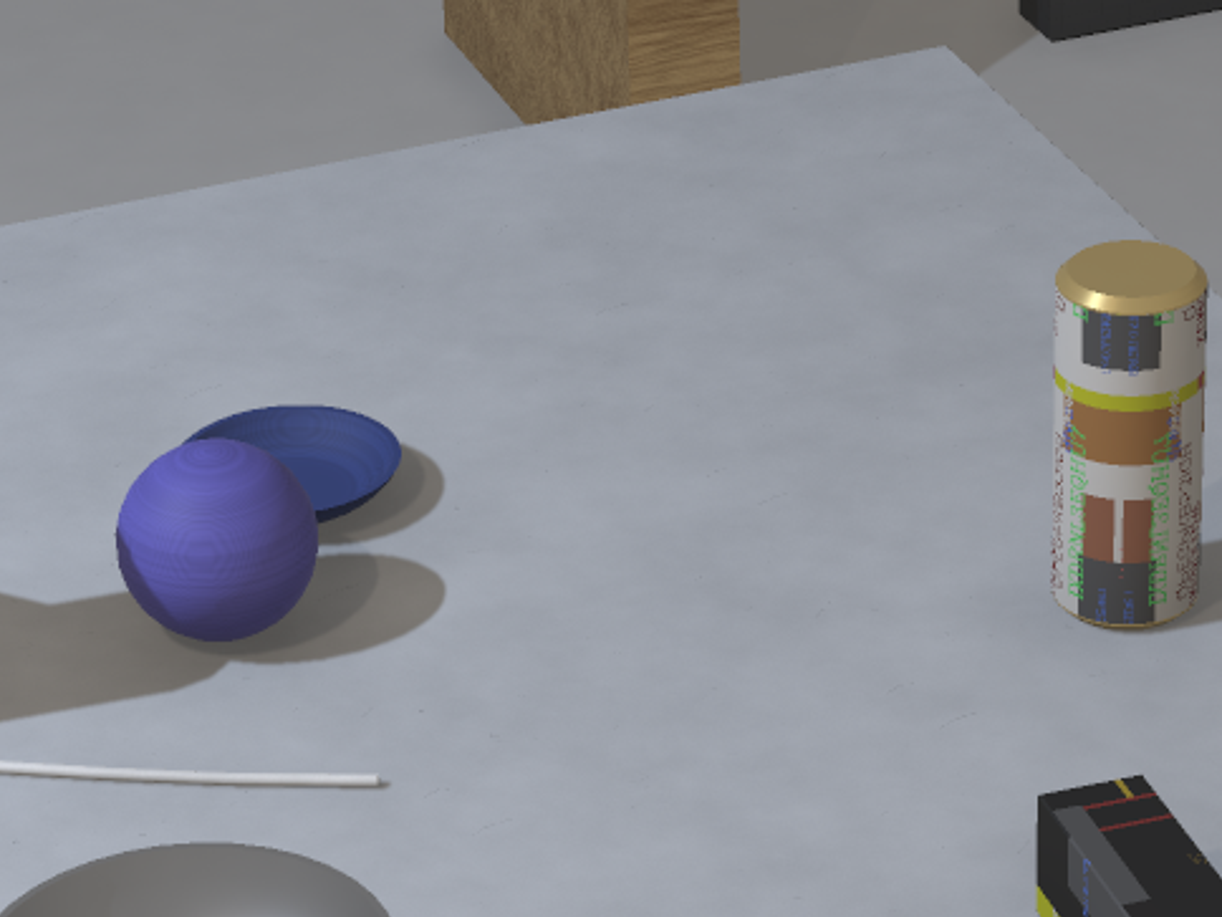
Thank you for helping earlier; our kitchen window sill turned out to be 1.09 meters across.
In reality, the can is 0.05 meters wide.
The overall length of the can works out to 0.14 meters.
